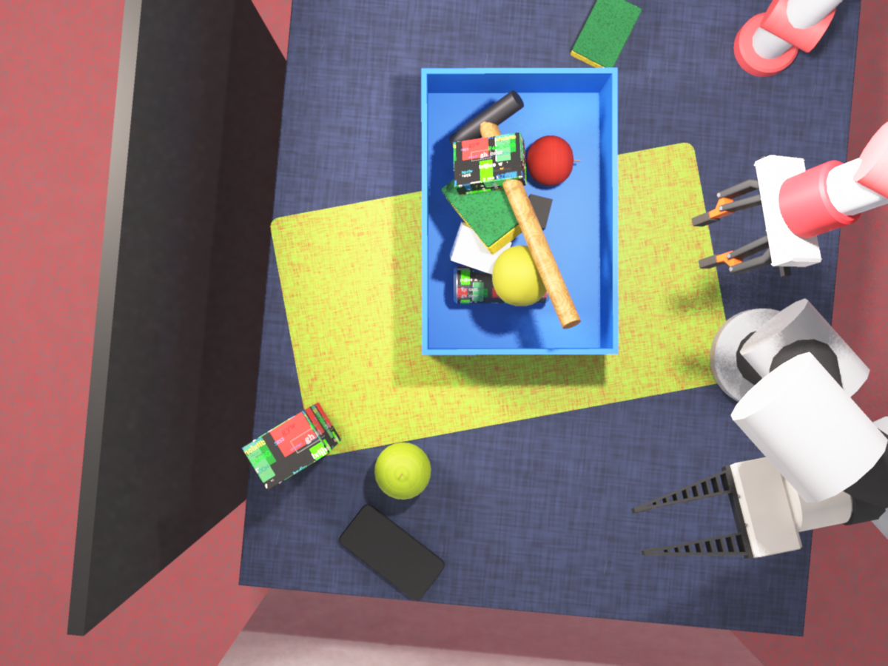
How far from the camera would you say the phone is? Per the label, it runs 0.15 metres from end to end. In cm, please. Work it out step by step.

True span ≈ 15.0 cm, as given
Endpoints: (351, 521), (431, 582)
Span in pixels = √((431 - 351)² + (582 - 521)²) = 101 px
Focal length ≈ 1080 px
Distance = focal length · true span / span in pixels = 1080 · 15.0 / 101 = 160.4 cm
